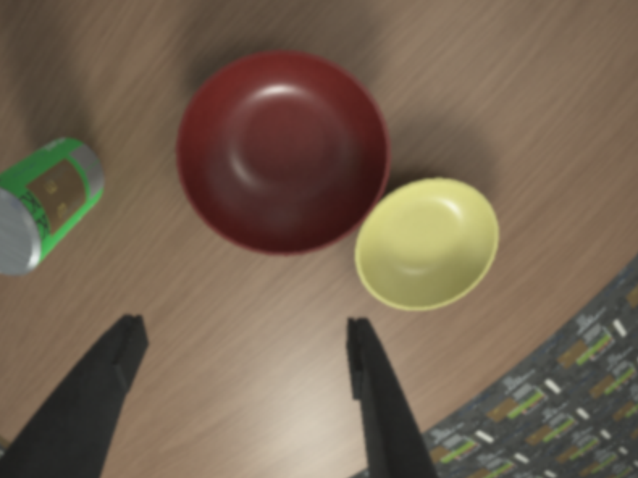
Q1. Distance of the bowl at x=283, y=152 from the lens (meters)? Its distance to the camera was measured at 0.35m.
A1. 0.35m

